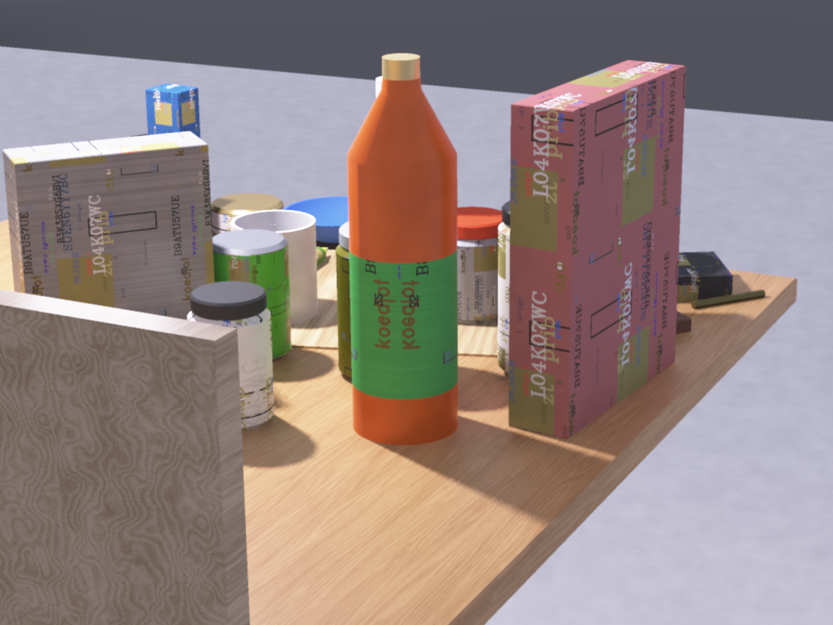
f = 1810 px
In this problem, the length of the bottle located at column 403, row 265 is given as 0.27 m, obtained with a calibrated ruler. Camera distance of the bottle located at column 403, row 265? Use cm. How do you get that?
True span = 27.0 cm (from the question)
Endpoints: (401, 53), (404, 445)
Span in the image = sqrt((404 - 401)^2 + (445 - 53)^2) = 392 px
Depth = focal length * true span / span in the image = 1810 * 27.0 / 392 = 124.7 cm
